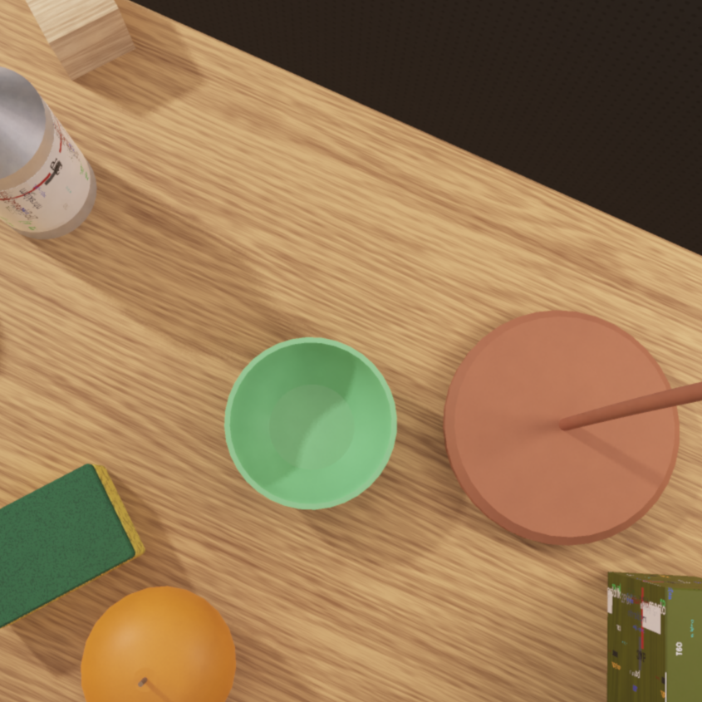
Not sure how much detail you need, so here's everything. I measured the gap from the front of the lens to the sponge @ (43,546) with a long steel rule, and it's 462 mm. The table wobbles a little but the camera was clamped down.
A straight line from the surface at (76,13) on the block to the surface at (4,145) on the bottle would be 127 mm long.
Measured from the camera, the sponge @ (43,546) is 462 mm away.
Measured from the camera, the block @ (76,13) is 500 mm away.
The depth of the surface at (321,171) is 536 mm.
